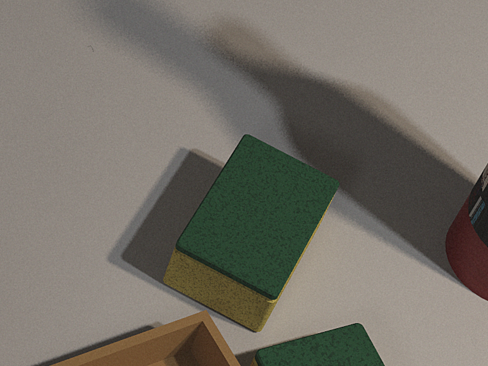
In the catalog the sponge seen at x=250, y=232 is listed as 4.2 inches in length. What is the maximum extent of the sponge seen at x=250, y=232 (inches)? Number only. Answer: 4.2
